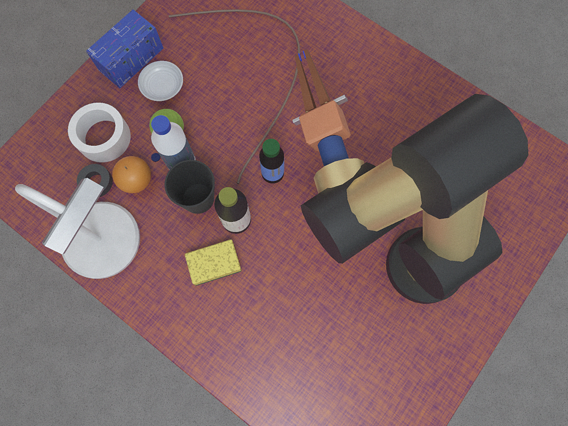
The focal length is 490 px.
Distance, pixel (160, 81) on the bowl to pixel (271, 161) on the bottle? 33.5 centimetres
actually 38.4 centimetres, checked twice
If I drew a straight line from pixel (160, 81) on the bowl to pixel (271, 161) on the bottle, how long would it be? 38.4 centimetres
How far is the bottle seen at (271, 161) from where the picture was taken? 99.8 centimetres
